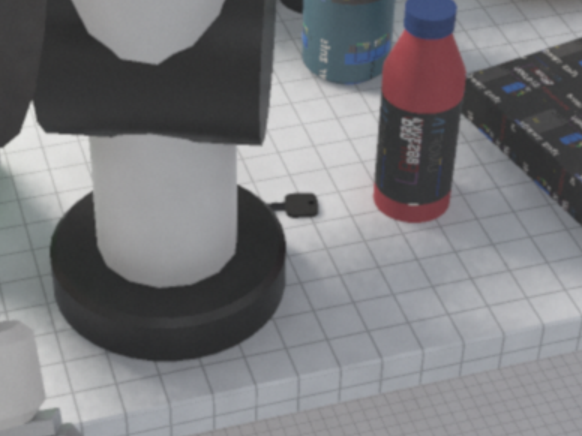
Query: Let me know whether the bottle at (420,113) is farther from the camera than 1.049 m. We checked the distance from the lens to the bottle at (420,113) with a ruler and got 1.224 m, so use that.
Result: yes
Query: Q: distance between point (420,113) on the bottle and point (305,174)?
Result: 0.164 m
